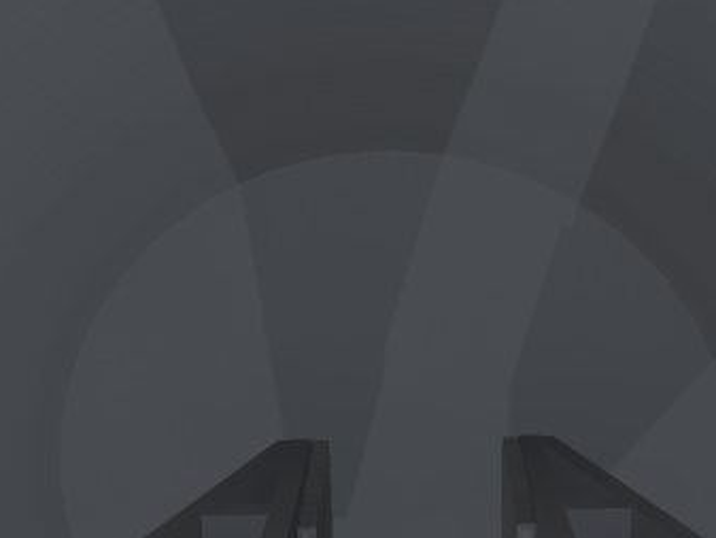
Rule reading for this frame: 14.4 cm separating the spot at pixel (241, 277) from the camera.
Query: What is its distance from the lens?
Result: 14.4 cm.
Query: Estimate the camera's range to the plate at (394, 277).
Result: 14.2 cm.
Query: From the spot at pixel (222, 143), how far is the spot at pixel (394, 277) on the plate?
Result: 2.4 cm.
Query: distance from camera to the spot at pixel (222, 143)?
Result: 13.7 cm.
